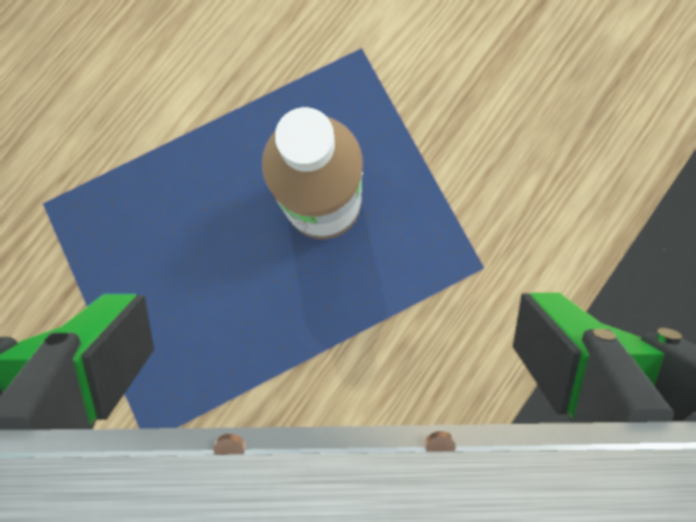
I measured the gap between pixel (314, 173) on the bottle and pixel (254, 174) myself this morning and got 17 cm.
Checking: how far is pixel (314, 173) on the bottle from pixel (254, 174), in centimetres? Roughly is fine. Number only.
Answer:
17
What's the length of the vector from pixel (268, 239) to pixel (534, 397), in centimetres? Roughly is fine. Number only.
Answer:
127
